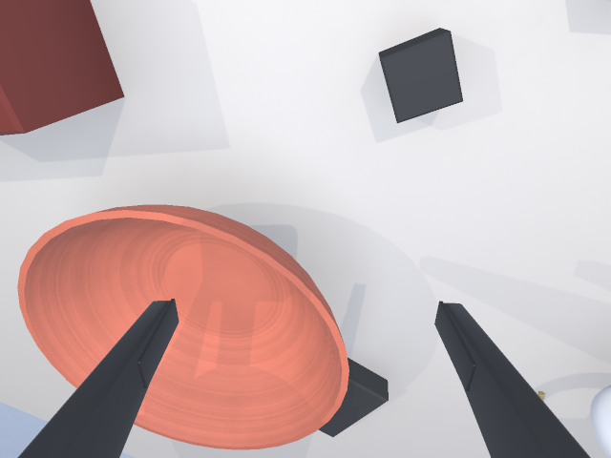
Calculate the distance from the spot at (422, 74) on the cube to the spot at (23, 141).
approx 186 mm
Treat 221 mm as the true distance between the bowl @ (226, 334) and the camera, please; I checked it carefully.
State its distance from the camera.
It's 221 mm away.
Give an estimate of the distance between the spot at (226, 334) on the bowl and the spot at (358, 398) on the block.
Straight line: 88 mm.
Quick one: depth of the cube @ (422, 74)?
Depth: 116 mm.
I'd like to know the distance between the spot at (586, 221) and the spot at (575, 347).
Straight line: 79 mm.
